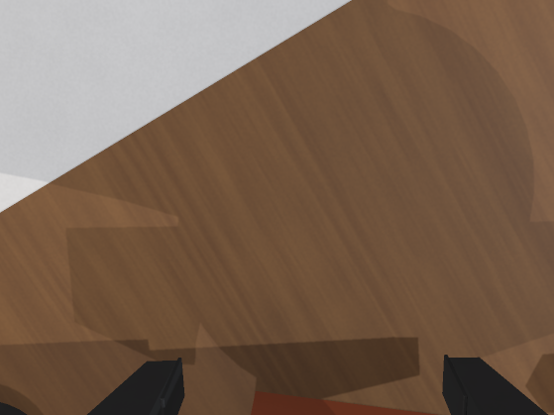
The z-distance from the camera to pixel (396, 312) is 14.1 centimetres.
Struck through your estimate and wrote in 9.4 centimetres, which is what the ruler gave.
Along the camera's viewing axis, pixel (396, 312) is 9.4 centimetres out.
